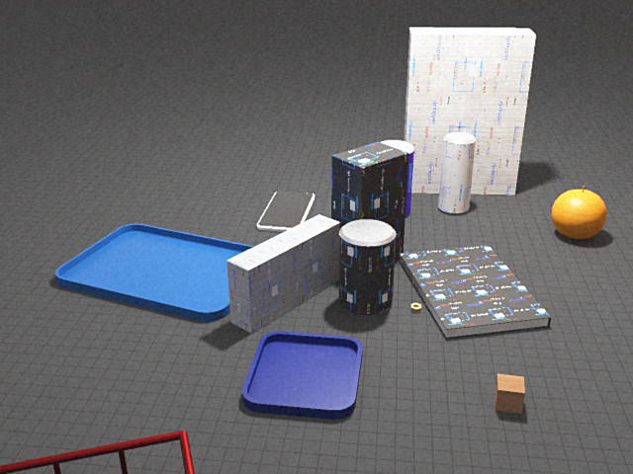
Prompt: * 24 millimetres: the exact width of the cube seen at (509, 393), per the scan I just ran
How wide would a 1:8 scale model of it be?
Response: 3 millimetres.

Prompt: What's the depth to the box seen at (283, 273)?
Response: About 745 millimetres.

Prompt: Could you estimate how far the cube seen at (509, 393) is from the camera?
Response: About 618 millimetres.

